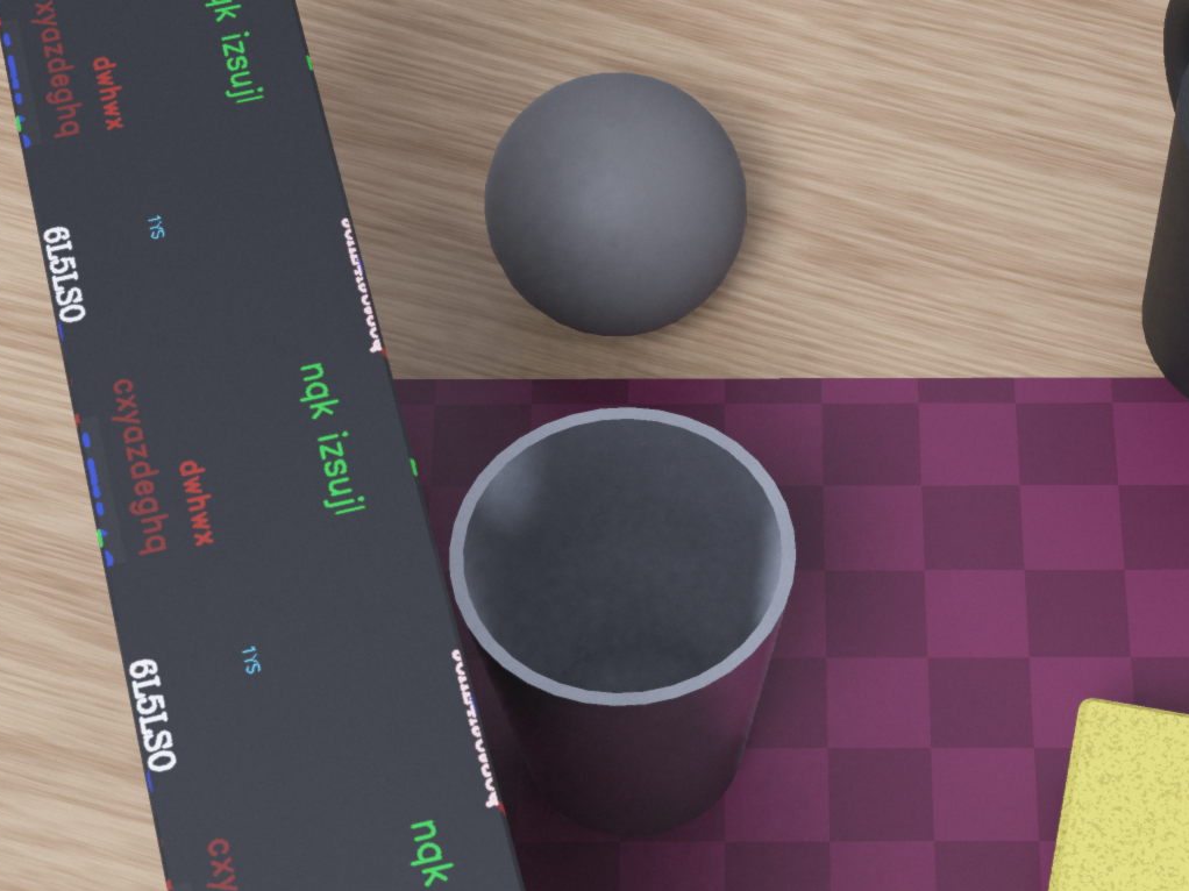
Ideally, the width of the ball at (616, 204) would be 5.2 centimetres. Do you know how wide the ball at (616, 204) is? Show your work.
Distance ≈ 83.9 cm
Edges: (484, 204), (746, 204)
Span in pixels = 746 − 484 = 262 px
Focal length ≈ 3360 px
True span = distance × span in pixels ÷ focal length = 83.9 × 262 ÷ 3360 = 6.5 cm
